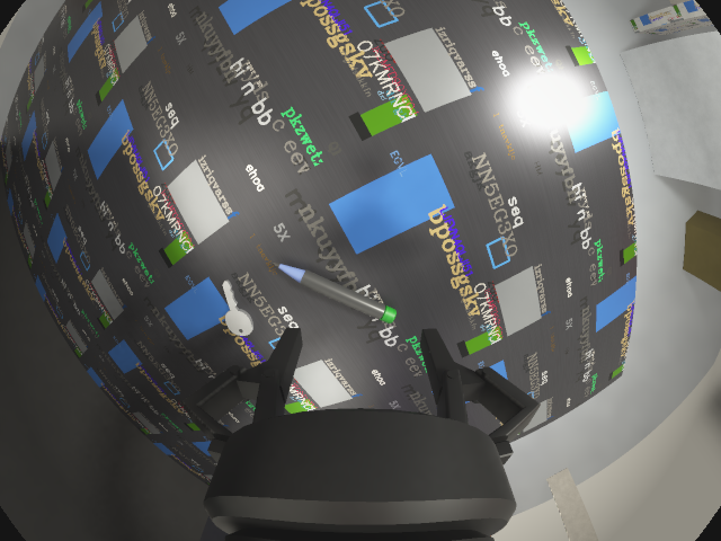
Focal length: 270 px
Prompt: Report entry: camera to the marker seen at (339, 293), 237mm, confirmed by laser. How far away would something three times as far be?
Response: 711mm

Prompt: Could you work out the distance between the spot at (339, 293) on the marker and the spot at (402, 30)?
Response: 243mm

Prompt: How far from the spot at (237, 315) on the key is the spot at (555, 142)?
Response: 369mm

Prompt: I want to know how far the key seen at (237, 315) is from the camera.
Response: 262mm

